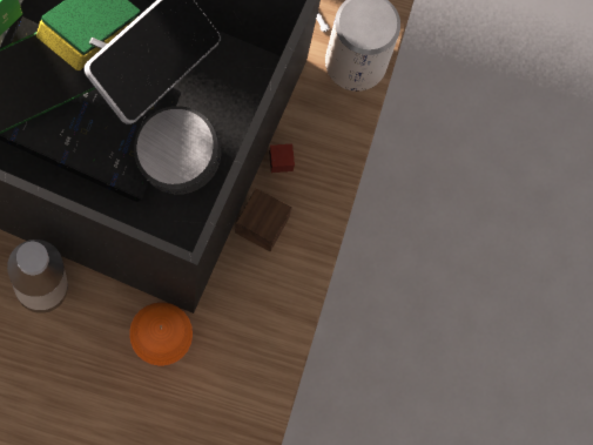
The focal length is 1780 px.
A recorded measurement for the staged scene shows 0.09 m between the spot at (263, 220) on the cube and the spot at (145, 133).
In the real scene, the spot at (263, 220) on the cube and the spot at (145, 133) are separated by 0.09 m, point to point.
